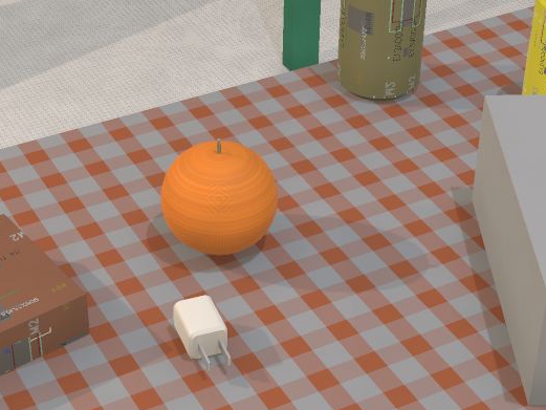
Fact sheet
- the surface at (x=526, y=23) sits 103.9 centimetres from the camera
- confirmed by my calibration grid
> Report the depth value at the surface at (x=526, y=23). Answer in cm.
103.9
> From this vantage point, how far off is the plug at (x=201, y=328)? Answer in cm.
72.8
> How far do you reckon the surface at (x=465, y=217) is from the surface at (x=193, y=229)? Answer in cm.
17.3
